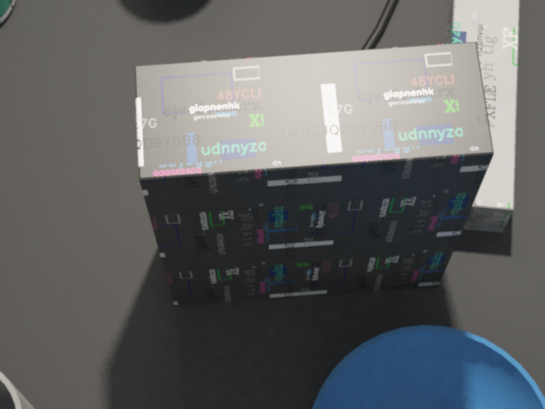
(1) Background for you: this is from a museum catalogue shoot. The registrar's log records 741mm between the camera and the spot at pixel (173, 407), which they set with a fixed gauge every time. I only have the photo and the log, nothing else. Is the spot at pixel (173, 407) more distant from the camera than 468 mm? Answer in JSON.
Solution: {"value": true}
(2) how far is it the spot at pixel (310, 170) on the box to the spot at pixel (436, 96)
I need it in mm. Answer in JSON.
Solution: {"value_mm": 71}
